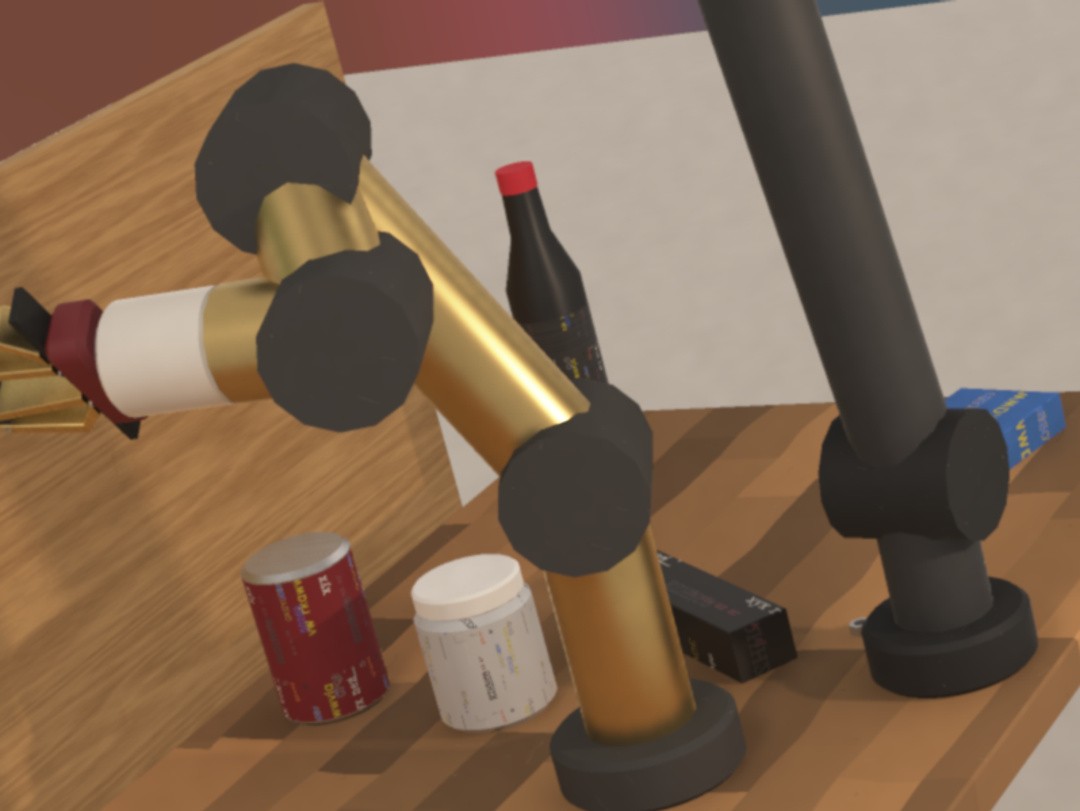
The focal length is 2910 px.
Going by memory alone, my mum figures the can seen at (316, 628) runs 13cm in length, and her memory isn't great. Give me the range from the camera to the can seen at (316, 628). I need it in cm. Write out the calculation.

Real size ≈ 12.4 cm
Opposite edges: (289, 538), (343, 718)
Size in the image = √((343 − 289)² + (718 − 538)²) = 188 px
Depth = focal length × real size ÷ size in the image = 2910 × 12.4 ÷ 188 = 191.9 cm
